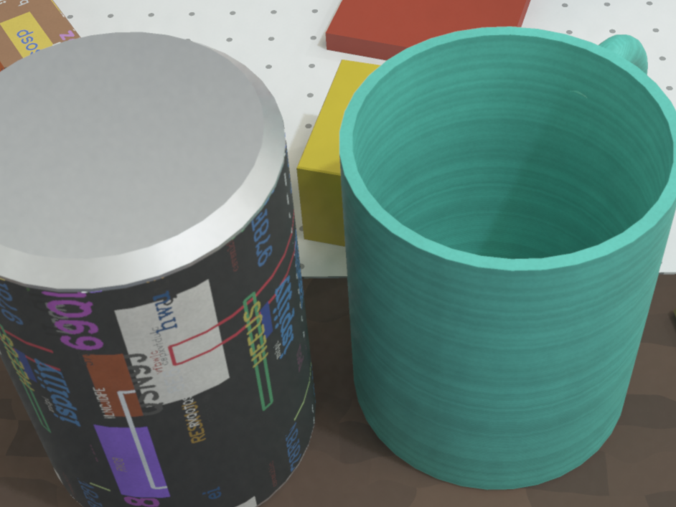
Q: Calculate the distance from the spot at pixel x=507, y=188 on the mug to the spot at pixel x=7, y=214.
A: ~5.8 in
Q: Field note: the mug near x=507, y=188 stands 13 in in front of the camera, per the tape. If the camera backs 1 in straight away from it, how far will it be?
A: 14 in
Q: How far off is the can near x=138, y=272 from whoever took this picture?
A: ~8.8 in
